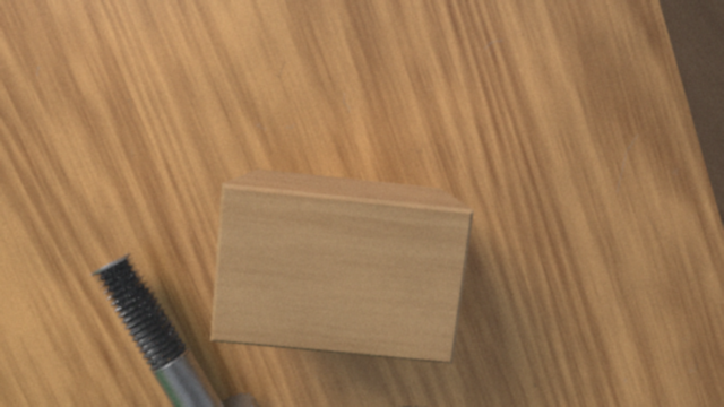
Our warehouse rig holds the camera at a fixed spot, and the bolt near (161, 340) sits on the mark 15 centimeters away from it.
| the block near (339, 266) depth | 11.8 centimeters. |
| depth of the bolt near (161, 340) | 15 centimeters. |
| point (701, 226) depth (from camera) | 16.8 centimeters. |
